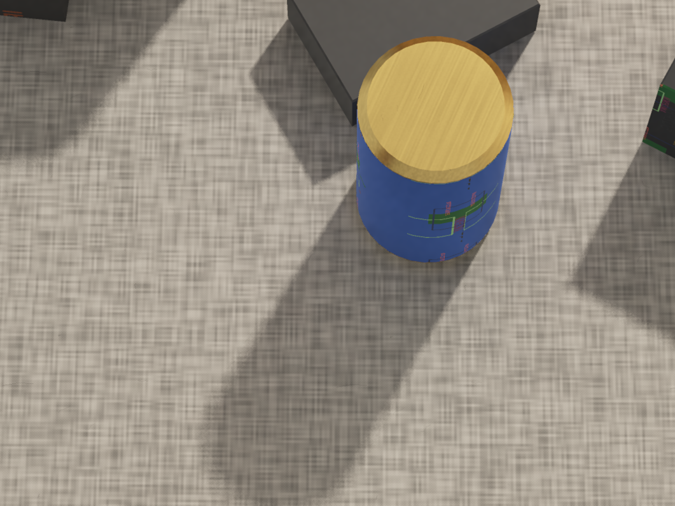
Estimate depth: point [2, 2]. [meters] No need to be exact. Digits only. 1.24
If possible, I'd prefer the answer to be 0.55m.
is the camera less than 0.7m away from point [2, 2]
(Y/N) N.
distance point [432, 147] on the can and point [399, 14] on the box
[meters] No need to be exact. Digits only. 0.13
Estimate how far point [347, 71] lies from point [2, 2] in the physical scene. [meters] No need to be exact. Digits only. 0.17
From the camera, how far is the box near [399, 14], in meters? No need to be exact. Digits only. 1.22
